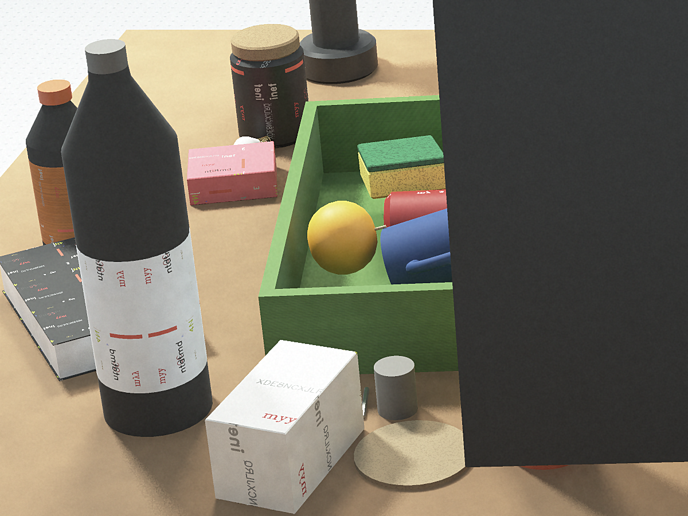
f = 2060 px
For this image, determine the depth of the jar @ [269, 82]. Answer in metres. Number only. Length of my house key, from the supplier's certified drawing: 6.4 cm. 2.06
